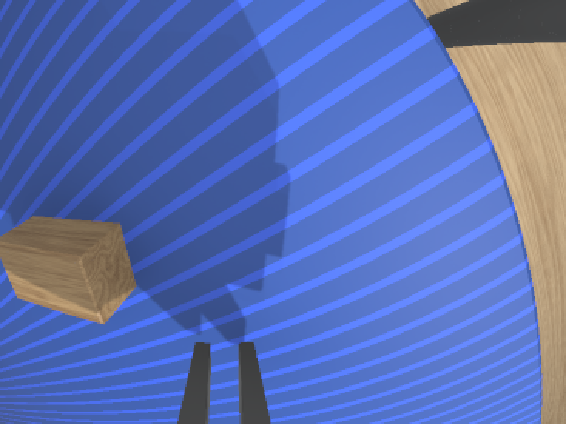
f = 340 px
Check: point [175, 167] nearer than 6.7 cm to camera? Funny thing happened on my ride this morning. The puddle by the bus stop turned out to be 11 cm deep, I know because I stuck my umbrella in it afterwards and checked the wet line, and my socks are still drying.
no
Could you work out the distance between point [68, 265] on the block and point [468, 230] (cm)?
approximately 12.9 cm
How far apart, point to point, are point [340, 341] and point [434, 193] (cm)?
approximately 6.5 cm
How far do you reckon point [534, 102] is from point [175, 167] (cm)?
approximately 108.6 cm
